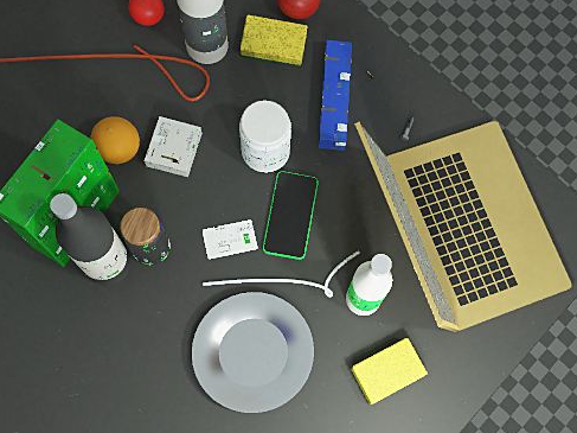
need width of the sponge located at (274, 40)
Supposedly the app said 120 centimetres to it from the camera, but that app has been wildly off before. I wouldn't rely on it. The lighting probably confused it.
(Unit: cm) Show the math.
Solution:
Distance from the camera ≈ 143.1 cm
Edge pixels: (270, 60), (277, 20)
Size in pixels = √((277 − 270)² + (60 − 20)²) = 41 px
Focal length ≈ 780 px
Actual size = distance from the camera × size in pixels ÷ focal length = 143.1 × 41 ÷ 780 = 7.5 cm
